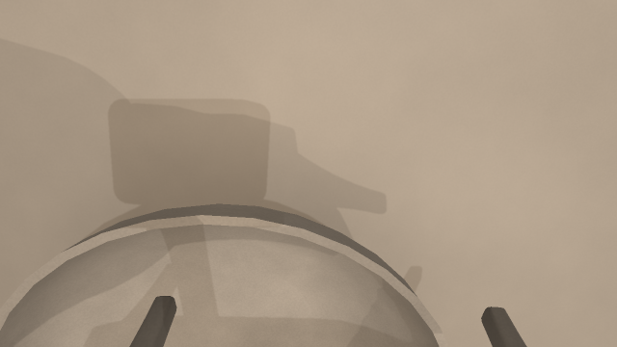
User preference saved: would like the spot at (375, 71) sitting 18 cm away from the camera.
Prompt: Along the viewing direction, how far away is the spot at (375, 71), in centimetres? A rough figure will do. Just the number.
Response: 15

